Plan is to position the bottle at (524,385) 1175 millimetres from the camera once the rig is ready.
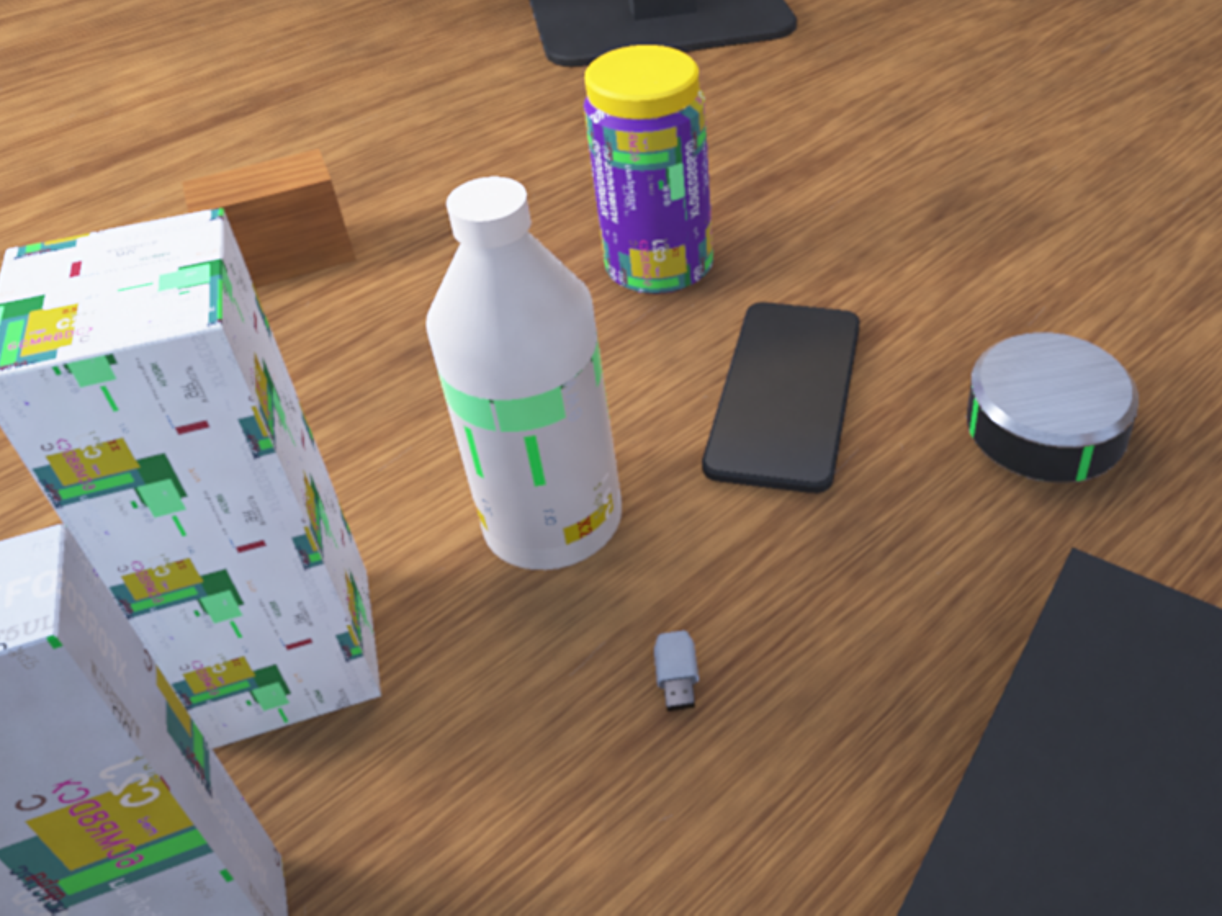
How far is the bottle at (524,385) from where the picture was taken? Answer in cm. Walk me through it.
True span ~ 6.5 cm
Opposite edges: (445, 392), (599, 353)
Span in the image = sqrt((599 - 445)**2 + (392 - 353)**2) = 159 px
Focal length ~ 1110 px
Depth = focal length * true span / span in the image = 1110 * 6.5 / 159 = 45.4 cm
